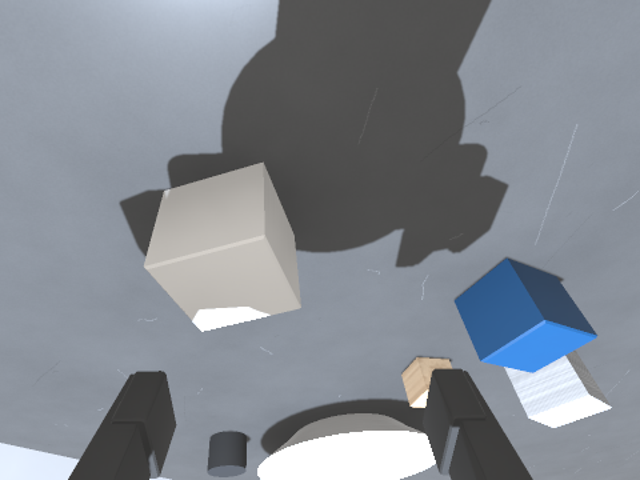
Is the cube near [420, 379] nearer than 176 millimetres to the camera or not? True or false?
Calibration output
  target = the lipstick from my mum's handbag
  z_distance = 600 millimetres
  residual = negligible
false
